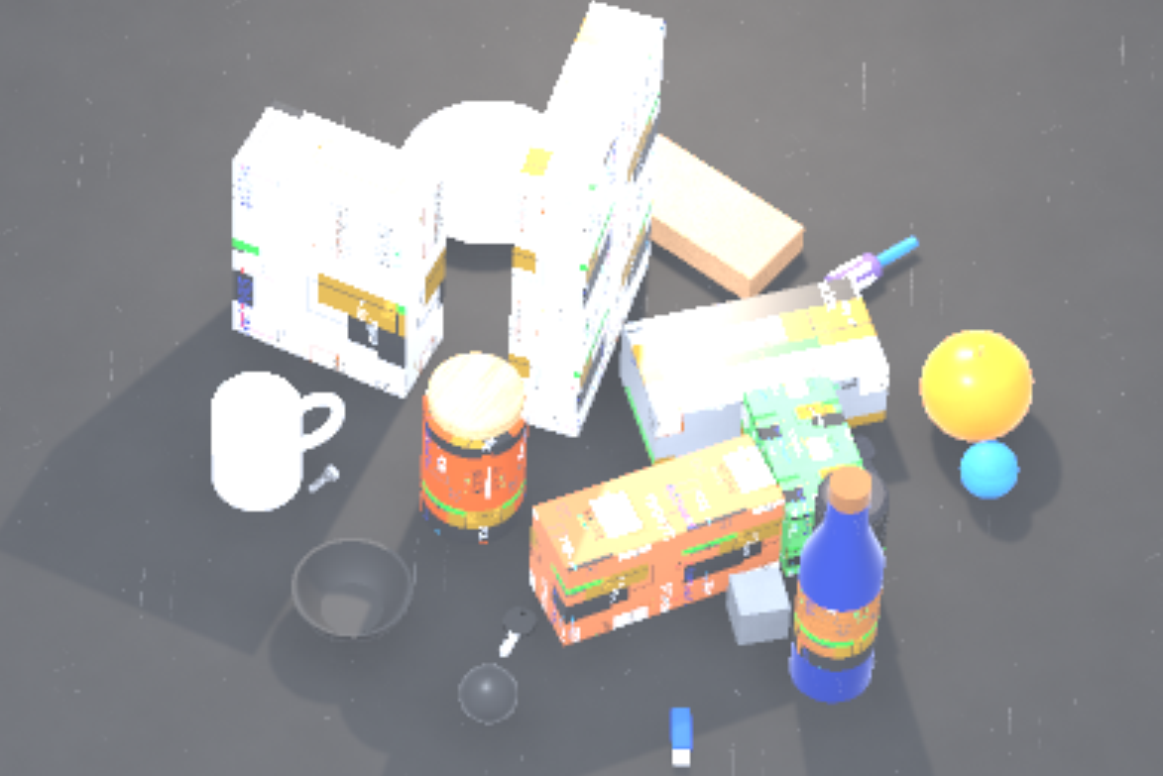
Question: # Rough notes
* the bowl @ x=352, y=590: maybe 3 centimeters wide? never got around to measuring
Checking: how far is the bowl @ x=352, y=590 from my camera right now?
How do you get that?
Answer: True span ~ 8.7 cm
Edges: (292, 590), (411, 590)
Apparent span = 411 - 292 = 119 px
Focal length ~ 7470 px
Distance from the camera = focal length * true span / apparent span = 7470 * 8.7 / 119 = 546.1 cm
